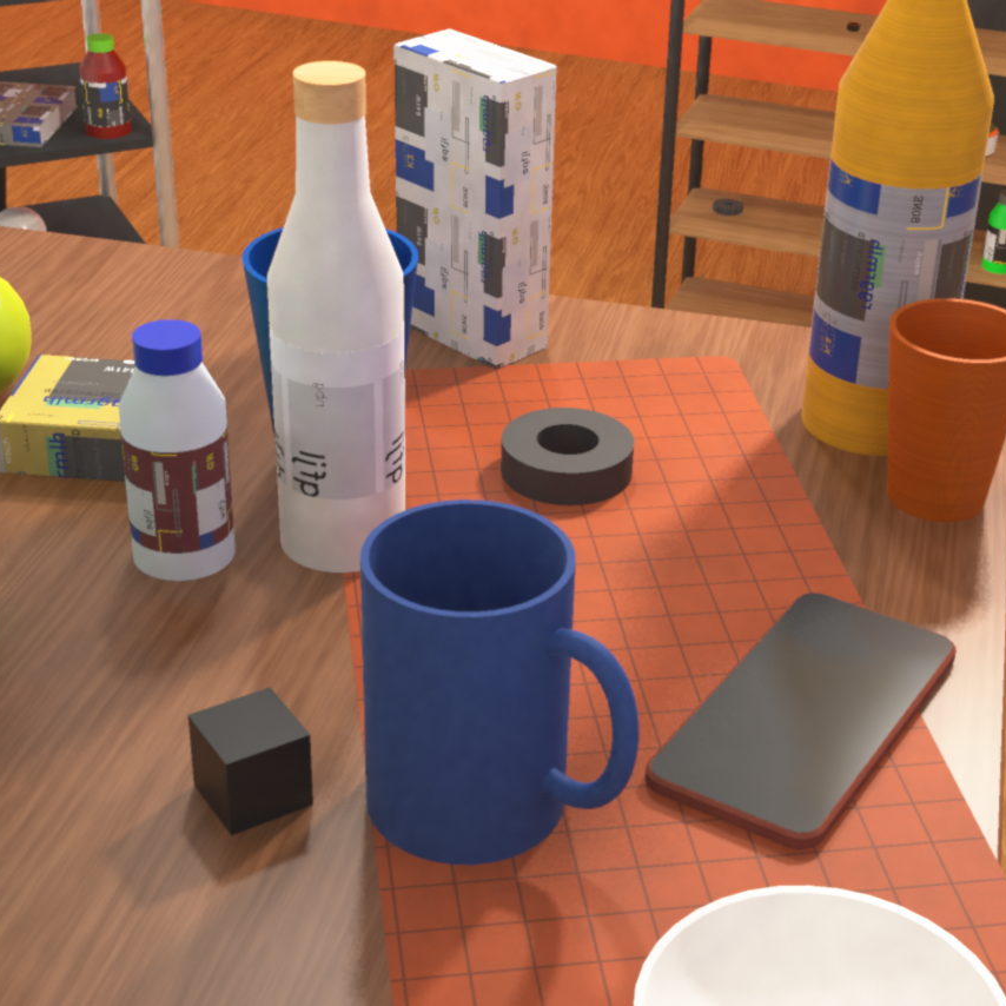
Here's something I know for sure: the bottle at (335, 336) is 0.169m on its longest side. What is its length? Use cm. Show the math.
Real size = 16.9 cm (given)
So the length is 16.9 cm.
